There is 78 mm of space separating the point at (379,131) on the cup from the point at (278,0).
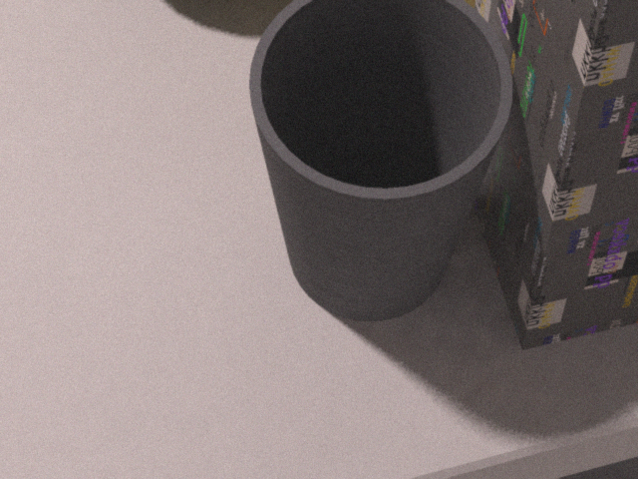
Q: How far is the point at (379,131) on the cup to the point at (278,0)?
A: 78 mm.
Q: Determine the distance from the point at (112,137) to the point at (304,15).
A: ~109 mm.
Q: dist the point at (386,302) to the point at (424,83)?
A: ~65 mm.
